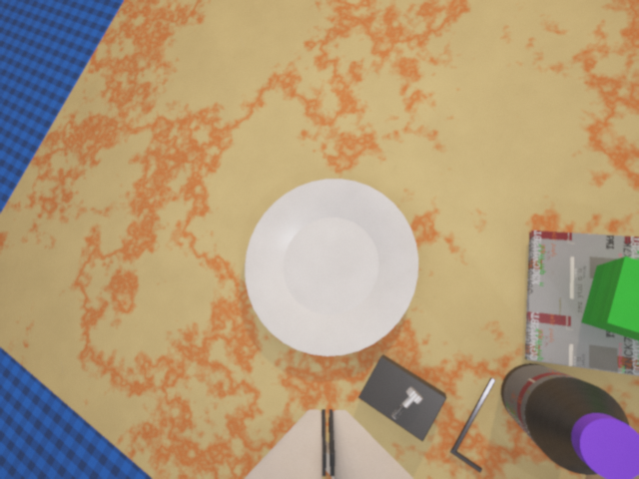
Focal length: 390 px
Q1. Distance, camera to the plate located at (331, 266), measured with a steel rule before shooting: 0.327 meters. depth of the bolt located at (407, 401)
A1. around 0.269 meters

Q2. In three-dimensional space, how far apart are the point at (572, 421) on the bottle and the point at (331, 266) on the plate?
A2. around 0.192 meters

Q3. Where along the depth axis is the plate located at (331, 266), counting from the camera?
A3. 0.327 meters

